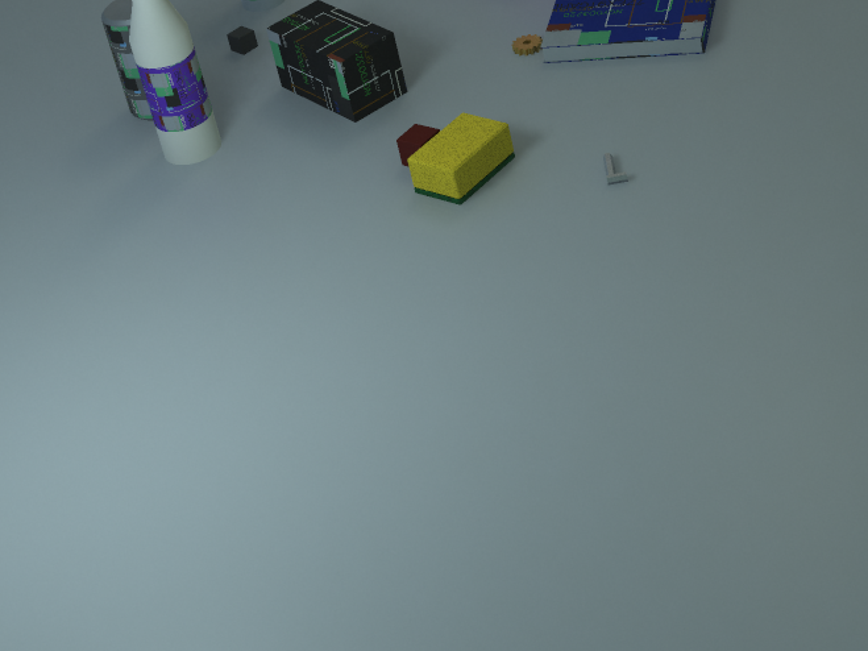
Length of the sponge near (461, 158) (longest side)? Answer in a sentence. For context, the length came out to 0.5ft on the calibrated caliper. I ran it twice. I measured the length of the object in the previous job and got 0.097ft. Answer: You said it's 0.5ft.
